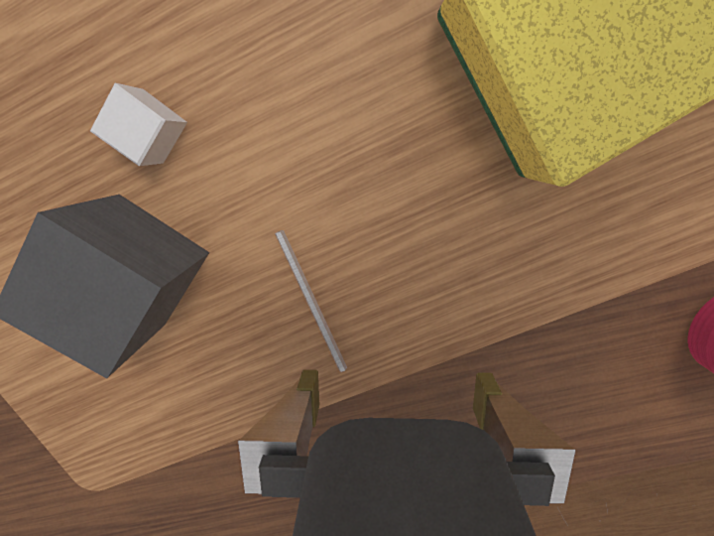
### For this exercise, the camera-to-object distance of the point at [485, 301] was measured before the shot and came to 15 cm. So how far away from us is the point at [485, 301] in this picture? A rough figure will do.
15 cm

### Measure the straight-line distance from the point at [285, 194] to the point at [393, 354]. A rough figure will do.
8 cm

